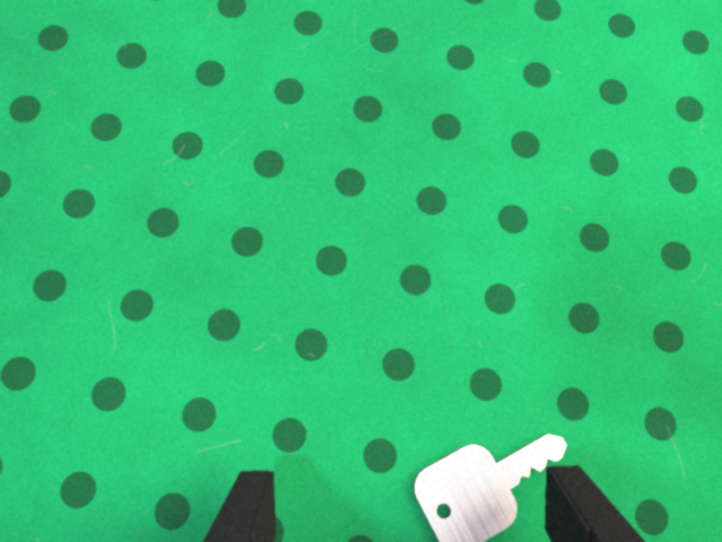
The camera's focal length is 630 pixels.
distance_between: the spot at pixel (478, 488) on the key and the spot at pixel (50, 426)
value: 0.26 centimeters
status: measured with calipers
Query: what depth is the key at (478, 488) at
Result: about 16.8 centimeters
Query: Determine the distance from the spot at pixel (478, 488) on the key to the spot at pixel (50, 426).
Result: Roughly 11.6 centimeters. The 0.26 centimeters figure must have the wrong number or unit.
